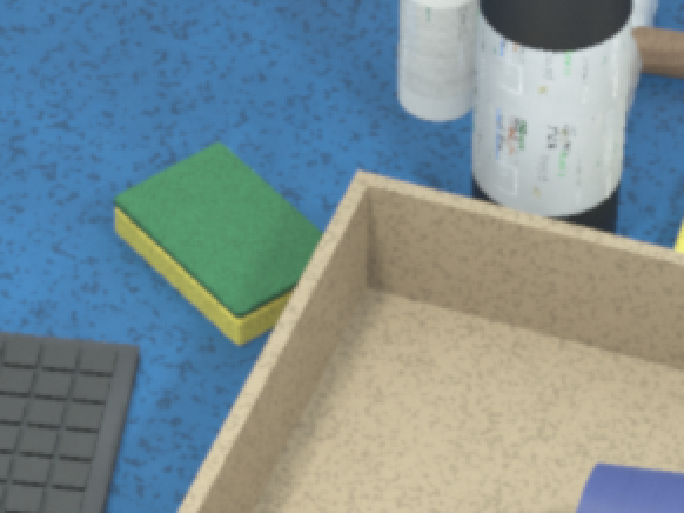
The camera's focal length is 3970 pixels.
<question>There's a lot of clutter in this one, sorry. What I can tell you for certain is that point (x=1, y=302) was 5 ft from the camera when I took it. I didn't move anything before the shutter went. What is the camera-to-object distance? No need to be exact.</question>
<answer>5 ft</answer>
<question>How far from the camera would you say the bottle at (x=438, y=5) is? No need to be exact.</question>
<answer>5 ft</answer>
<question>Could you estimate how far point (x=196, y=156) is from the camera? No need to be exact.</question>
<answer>5 ft</answer>
